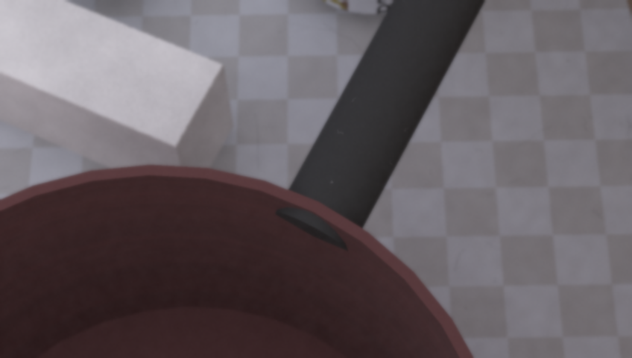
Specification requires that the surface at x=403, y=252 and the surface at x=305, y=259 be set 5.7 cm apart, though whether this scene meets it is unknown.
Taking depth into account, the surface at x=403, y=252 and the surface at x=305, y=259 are 7.4 cm apart.
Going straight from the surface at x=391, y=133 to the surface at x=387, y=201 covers 10 cm.
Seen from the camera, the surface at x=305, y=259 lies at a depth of 33.7 cm.
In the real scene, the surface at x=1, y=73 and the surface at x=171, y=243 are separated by 8.6 cm, point to point.
